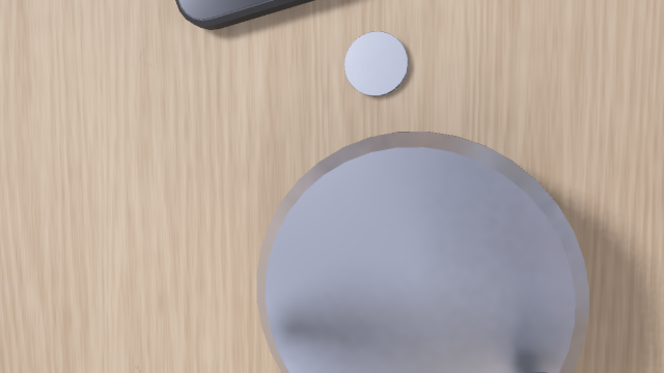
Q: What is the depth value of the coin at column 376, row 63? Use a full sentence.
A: In camera coordinates, the coin at column 376, row 63 has a depth of 0.164m.
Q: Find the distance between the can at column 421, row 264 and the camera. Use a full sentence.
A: The camera sees the can at column 421, row 264 at a depth of 0.132m.
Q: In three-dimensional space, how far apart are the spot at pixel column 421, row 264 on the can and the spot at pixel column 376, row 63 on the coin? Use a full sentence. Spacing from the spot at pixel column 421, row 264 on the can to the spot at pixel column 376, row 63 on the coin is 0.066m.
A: The straight-line distance between the spot at pixel column 421, row 264 on the can and the spot at pixel column 376, row 63 on the coin is 0.066m.
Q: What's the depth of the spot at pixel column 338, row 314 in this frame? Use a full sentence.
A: The spot at pixel column 338, row 314 sits 0.137m from the camera.
